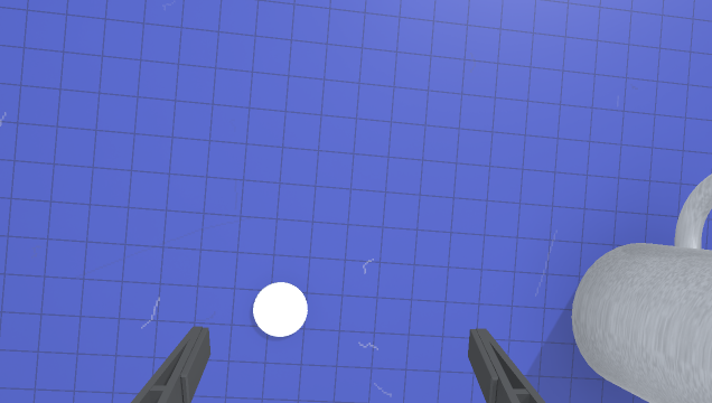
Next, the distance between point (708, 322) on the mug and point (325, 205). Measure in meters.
0.147 m
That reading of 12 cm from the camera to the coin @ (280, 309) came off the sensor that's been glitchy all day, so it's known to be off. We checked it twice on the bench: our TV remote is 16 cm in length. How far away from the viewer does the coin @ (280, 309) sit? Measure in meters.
0.237 m
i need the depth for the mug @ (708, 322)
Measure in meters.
0.185 m
